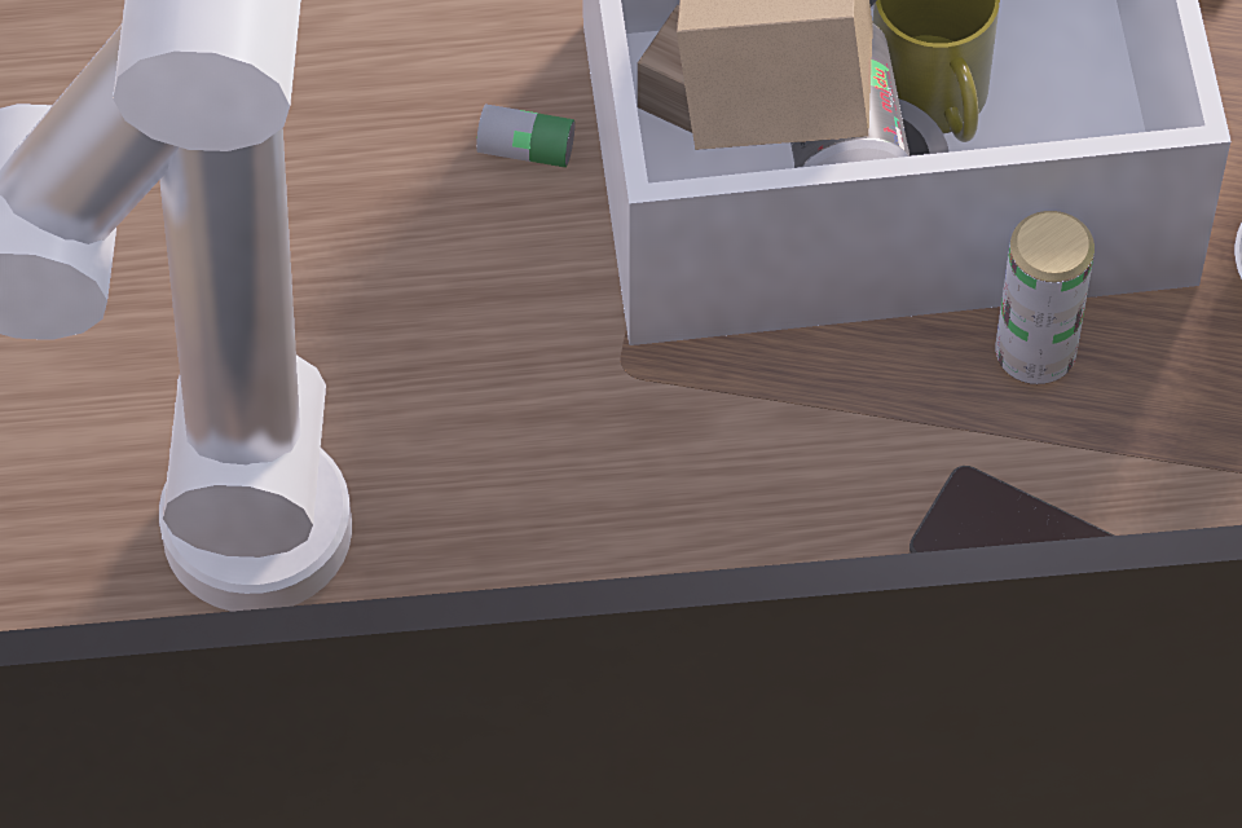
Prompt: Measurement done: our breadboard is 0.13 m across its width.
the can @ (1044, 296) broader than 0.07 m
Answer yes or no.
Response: no

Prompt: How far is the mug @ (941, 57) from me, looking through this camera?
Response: 2.78 m

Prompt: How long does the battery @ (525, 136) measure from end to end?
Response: 0.06 m

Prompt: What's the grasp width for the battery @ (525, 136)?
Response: 0.03 m

